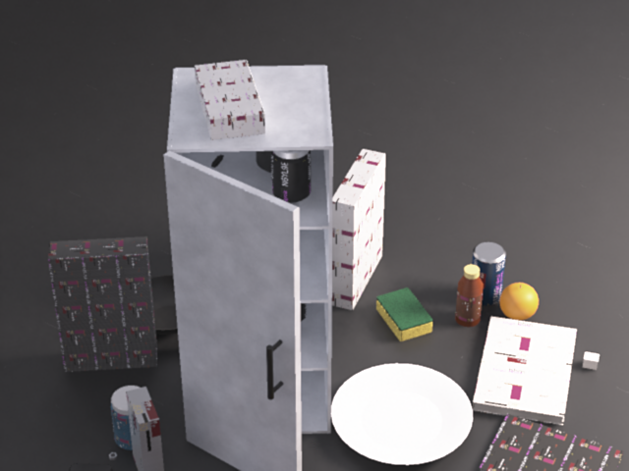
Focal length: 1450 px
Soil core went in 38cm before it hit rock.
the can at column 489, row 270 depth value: 292cm
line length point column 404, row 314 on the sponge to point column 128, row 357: 56cm
